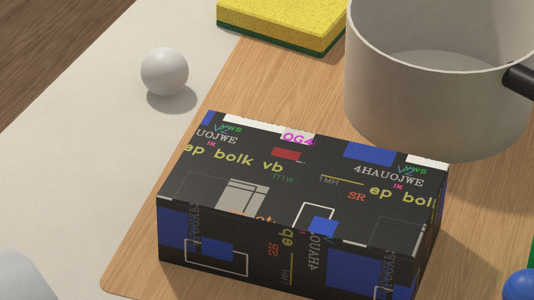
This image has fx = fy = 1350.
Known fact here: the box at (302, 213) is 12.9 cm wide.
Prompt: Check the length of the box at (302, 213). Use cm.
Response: 21 cm

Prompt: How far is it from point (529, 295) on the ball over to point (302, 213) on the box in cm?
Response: 17.4 cm

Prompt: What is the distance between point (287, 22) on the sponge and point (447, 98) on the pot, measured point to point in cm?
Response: 21.7 cm

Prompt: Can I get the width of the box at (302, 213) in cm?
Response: 12.9 cm

